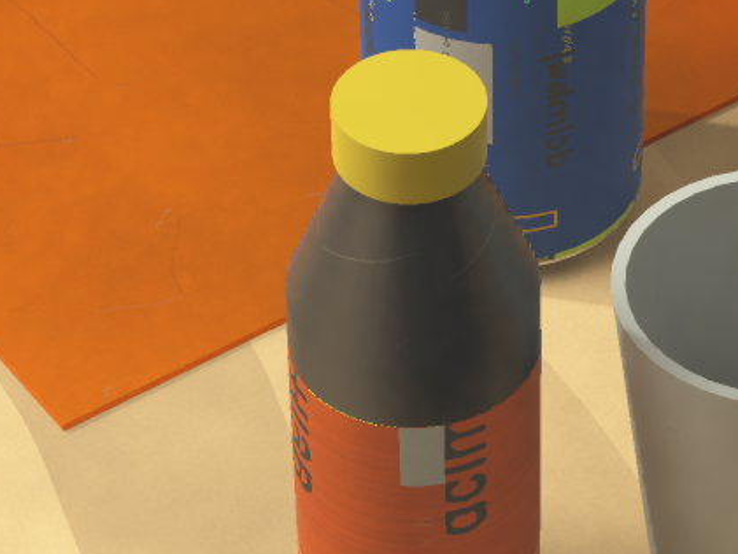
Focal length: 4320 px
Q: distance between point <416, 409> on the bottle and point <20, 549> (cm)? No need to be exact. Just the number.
14
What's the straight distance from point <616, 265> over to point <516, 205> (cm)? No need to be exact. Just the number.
10
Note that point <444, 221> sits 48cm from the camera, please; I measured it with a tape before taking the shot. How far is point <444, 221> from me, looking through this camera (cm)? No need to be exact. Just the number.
48
